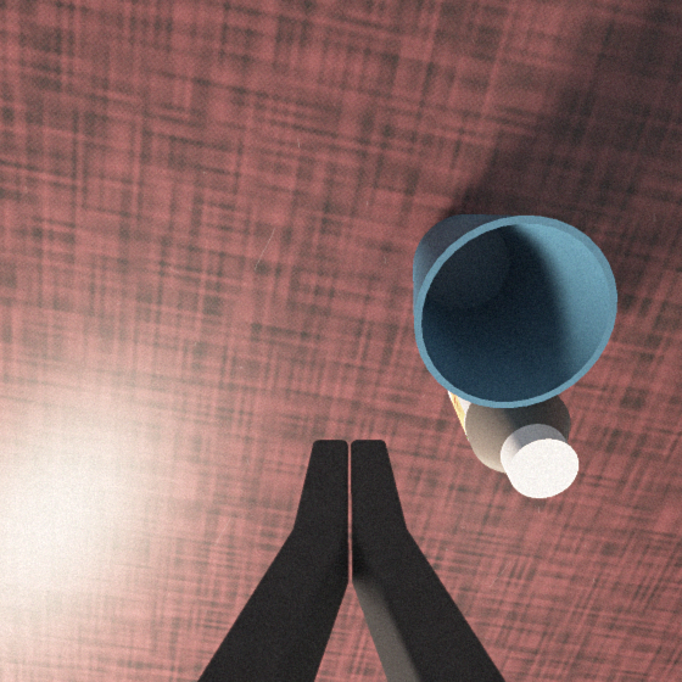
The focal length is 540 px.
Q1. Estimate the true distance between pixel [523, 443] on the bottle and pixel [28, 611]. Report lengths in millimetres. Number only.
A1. 389

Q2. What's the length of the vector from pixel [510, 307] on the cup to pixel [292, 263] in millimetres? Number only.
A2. 124

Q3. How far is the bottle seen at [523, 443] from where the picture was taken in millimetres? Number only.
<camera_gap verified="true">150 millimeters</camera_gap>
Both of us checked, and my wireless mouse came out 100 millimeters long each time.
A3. 150

